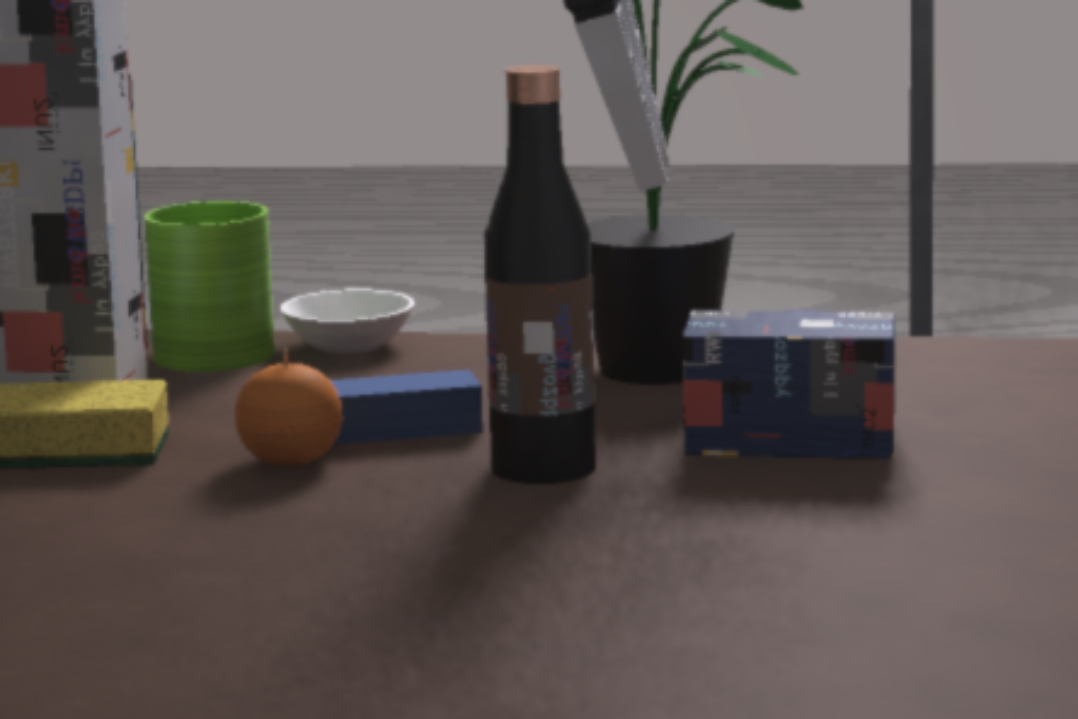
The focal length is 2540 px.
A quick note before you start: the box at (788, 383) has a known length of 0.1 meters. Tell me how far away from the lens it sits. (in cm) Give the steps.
Real size ≈ 10.0 cm (given)
Edges: (683, 382), (891, 386)
Size in pixels = √((891 - 683)² + (386 - 382)²) = 208 px
Distance = focal length · real size / size in pixels = 2540 · 10.0 / 208 = 122.1 cm
